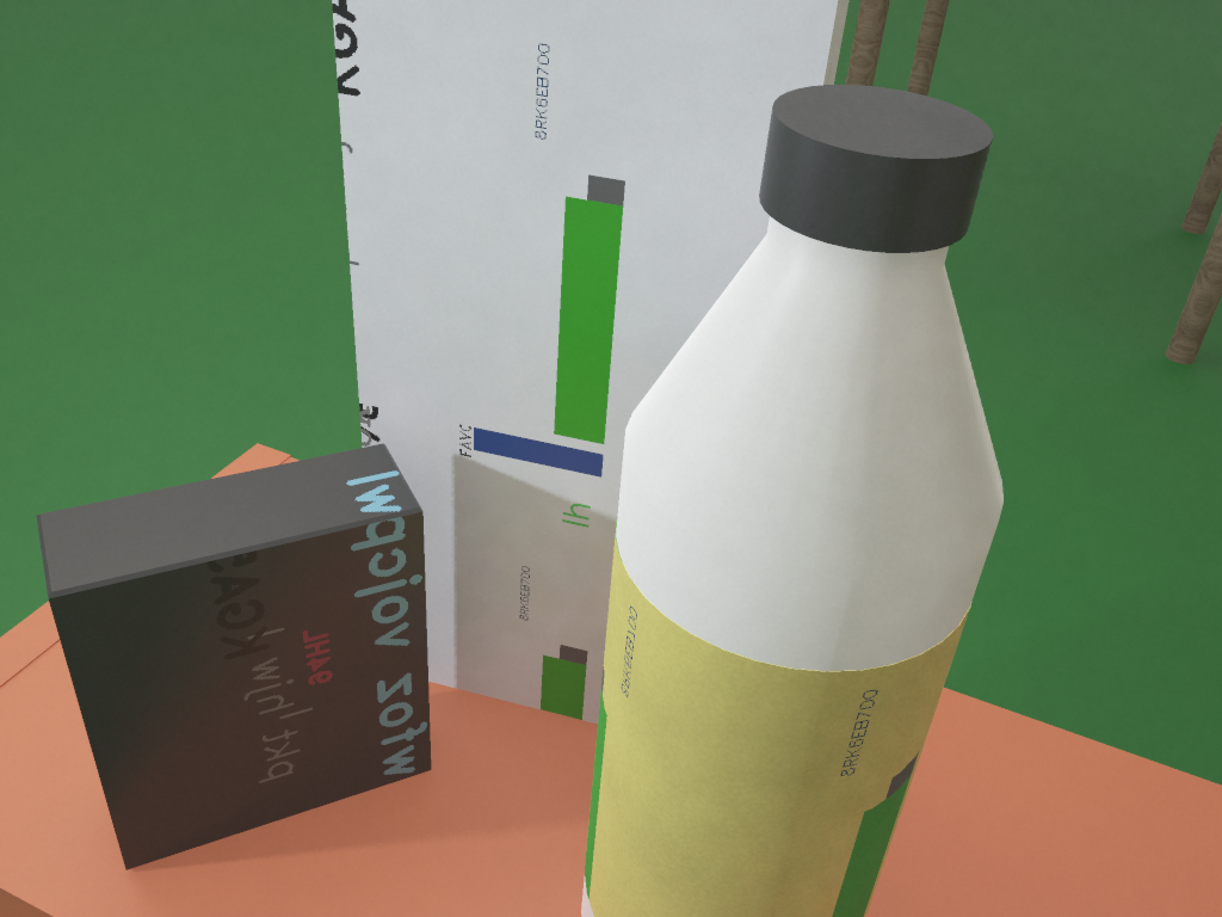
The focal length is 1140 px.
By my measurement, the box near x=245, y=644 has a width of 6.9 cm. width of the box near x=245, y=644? Width-wise, the box near x=245, y=644 comes in at 6.9 cm.
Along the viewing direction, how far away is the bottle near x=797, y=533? Along the camera's viewing axis, the bottle near x=797, y=533 is 15.5 cm out.
